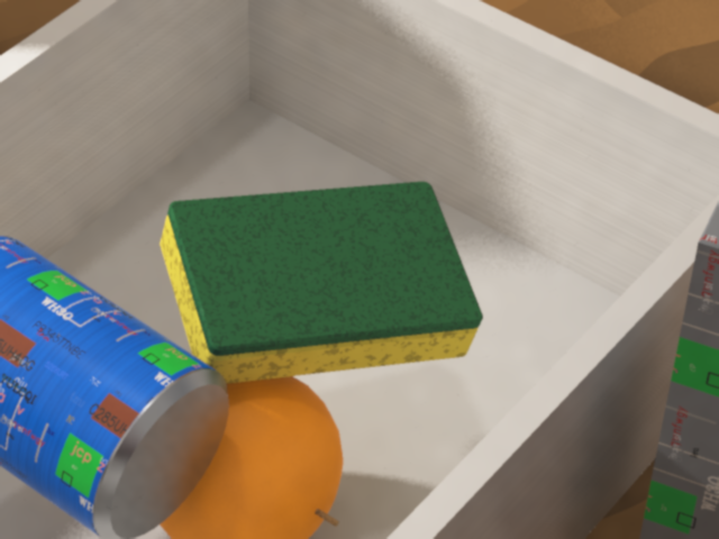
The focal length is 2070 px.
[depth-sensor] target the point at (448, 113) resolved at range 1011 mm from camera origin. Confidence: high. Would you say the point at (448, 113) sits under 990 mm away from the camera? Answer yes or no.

no

